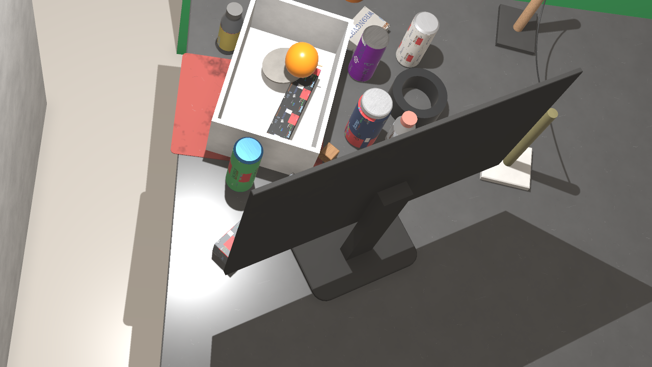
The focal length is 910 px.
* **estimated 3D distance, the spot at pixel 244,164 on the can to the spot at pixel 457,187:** 46 cm
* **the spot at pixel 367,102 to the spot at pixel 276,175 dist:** 22 cm
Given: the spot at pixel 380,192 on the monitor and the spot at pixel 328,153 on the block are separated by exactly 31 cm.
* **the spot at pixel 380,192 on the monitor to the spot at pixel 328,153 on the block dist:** 31 cm
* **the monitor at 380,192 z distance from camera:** 143 cm
